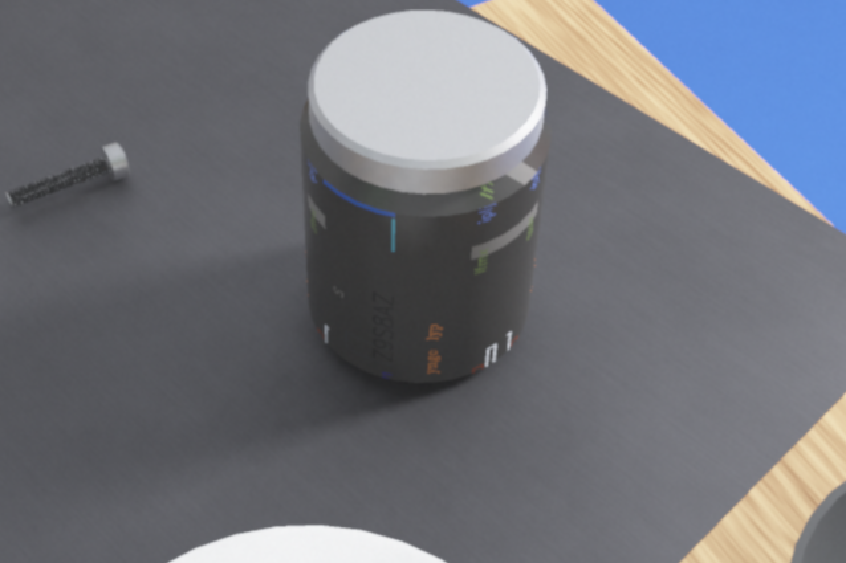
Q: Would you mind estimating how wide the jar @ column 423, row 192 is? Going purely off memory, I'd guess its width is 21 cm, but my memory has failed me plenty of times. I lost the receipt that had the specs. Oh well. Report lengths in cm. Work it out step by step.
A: Depth ≈ 47.9 cm
Edge pixels: (304, 196), (543, 196)
Size in pixels = 543 - 304 = 239 px
Focal length ≈ 1420 px
True size = depth × size in pixels / focal length = 47.9 × 239 / 1420 = 8.1 cm
